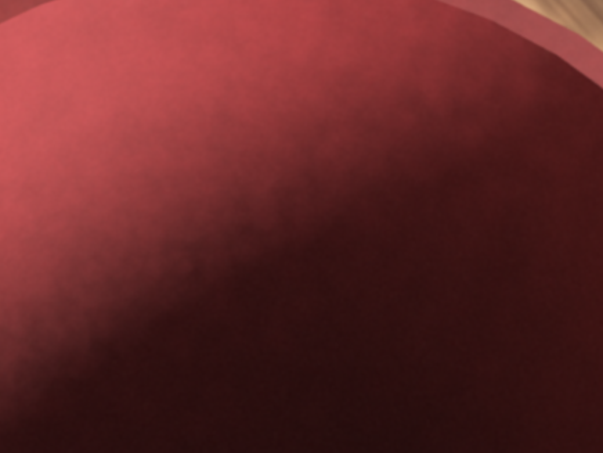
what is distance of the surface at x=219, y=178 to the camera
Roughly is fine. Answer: Looks like 0.28m.
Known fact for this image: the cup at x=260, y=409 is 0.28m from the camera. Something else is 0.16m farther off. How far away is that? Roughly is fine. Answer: That would be 0.44m.
